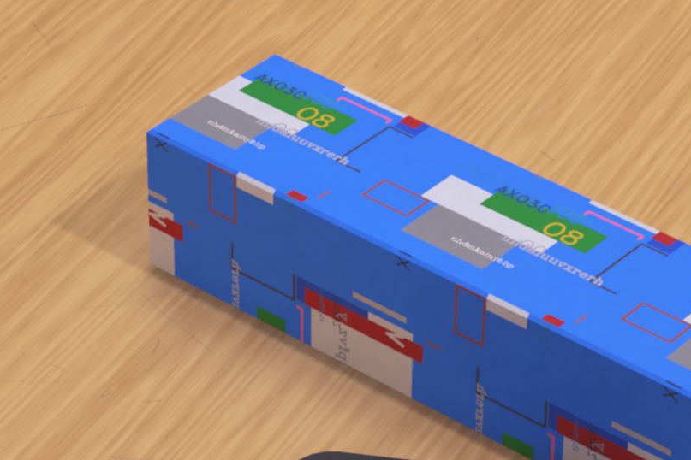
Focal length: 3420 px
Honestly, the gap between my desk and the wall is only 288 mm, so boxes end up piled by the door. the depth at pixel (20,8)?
about 846 mm
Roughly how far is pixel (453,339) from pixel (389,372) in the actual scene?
about 24 mm
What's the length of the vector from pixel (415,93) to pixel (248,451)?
about 142 mm
